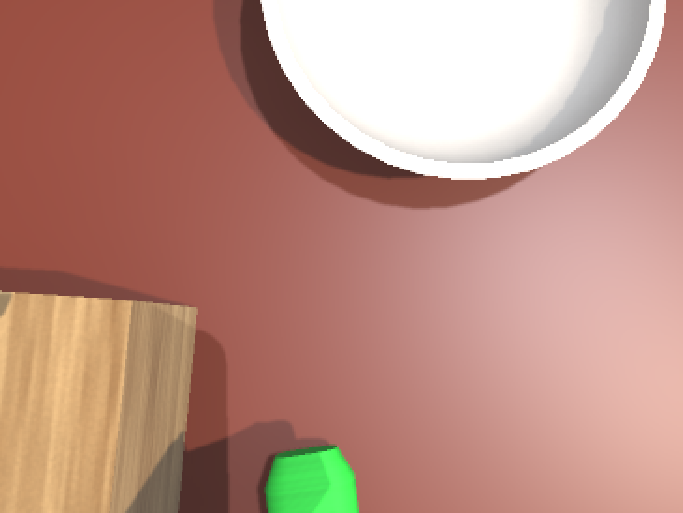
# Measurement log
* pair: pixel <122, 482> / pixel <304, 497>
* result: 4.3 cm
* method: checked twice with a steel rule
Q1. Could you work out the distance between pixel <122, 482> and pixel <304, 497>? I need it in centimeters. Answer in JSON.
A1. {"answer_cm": 4.3}

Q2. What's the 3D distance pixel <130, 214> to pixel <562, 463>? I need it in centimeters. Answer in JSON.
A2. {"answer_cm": 11}

